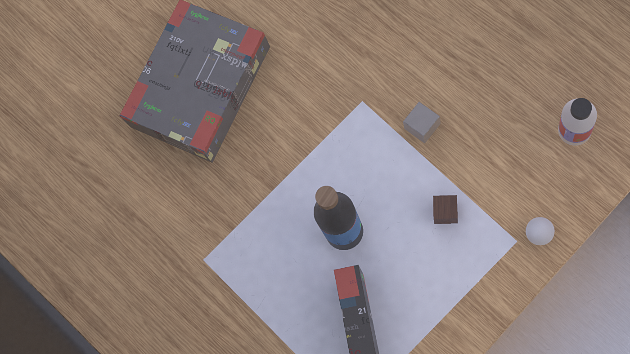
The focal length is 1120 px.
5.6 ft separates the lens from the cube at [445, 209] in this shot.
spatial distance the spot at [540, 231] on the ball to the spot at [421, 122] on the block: 0.8 ft
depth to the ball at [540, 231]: 5.5 ft
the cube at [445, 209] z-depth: 5.6 ft
